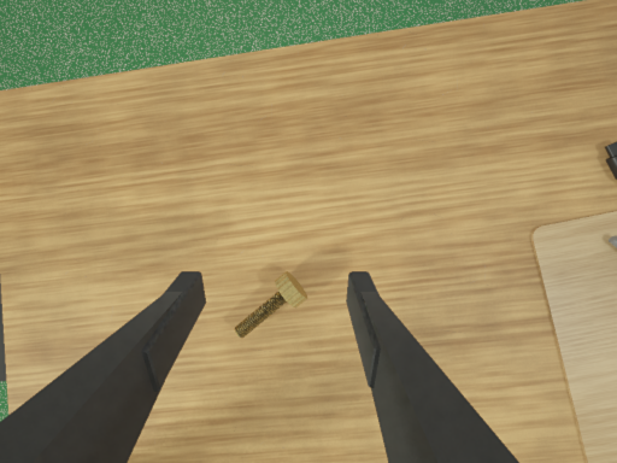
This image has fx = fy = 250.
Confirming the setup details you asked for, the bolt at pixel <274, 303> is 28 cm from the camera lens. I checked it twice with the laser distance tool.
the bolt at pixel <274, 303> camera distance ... 28 cm
